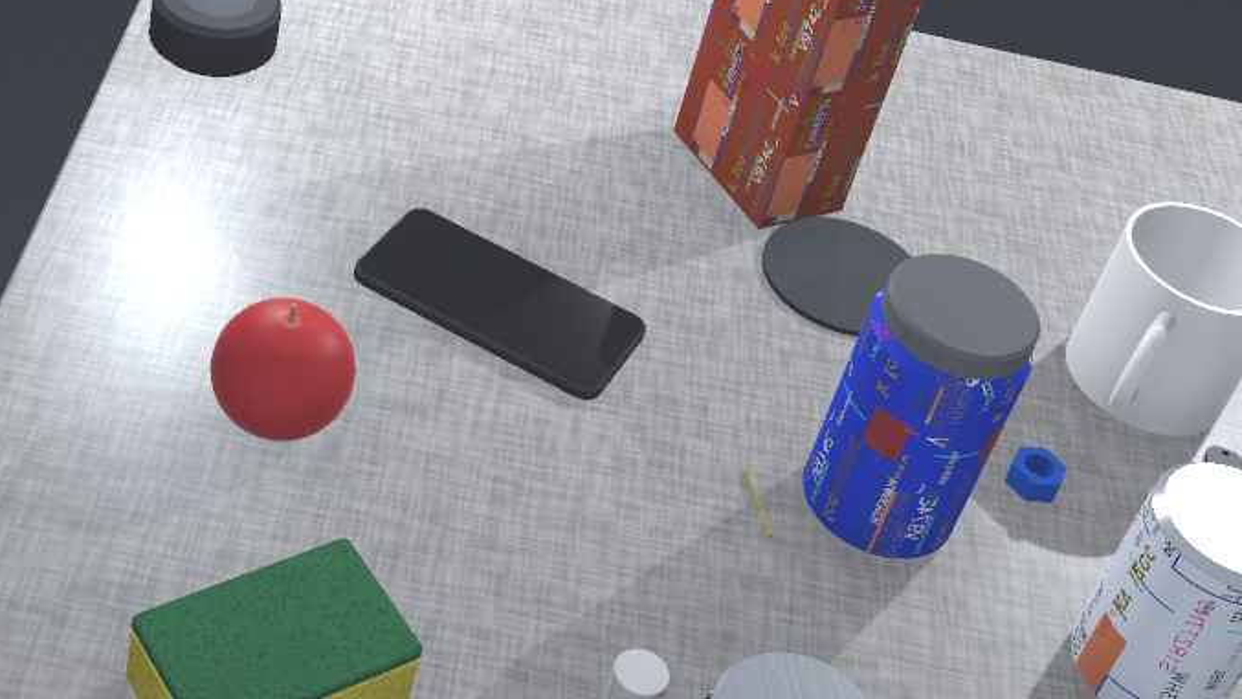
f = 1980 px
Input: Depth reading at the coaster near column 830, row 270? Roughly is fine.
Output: 1.13 m, roughly.
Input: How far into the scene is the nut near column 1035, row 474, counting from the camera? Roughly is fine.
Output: About 1.04 m from the camera.
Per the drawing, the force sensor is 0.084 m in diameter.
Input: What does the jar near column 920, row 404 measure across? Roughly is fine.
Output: I'd put it at 0.08 m.
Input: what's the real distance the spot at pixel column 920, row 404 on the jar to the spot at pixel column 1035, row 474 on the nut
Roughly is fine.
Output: It comes to 0.17 m.
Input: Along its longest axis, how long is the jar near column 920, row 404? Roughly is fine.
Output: I make the jar near column 920, row 404 about 0.15 m.
